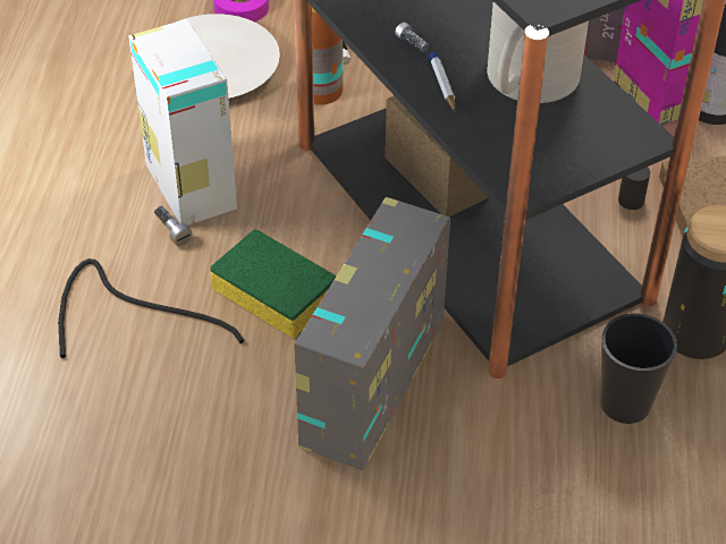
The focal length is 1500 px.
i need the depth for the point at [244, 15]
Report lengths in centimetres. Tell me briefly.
Depth: 181cm.
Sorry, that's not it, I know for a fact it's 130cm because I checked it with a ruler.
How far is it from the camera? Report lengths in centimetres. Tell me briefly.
The answer is 130cm.
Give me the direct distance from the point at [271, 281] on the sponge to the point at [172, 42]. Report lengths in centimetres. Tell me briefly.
Straight line: 19cm.
